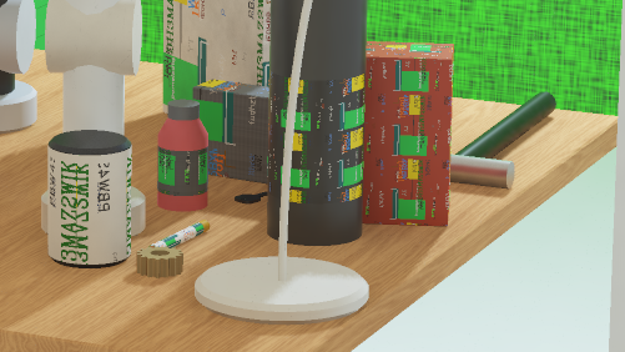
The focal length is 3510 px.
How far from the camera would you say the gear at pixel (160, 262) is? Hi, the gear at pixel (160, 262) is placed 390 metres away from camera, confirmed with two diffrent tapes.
It looks closer to 3.09 metres, so I'd double-check that 390 metres.

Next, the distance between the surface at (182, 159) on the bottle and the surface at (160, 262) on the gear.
around 0.22 metres

